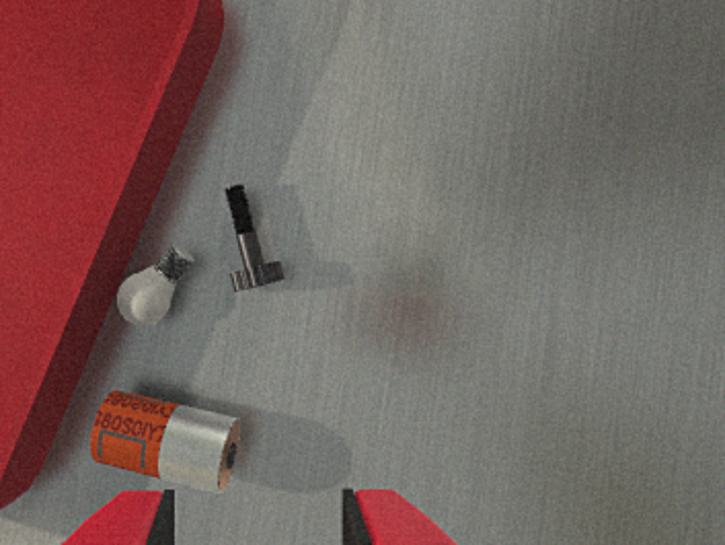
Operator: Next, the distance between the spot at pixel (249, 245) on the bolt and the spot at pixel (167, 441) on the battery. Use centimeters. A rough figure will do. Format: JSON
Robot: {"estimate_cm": 9}
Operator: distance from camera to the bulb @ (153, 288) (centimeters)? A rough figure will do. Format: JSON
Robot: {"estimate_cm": 29}
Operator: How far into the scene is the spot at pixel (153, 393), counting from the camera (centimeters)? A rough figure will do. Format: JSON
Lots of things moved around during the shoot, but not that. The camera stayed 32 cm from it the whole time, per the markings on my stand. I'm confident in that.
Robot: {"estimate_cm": 32}
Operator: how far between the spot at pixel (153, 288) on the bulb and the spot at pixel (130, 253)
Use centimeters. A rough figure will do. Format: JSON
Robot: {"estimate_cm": 3}
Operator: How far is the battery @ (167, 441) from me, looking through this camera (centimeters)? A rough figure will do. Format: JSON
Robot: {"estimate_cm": 29}
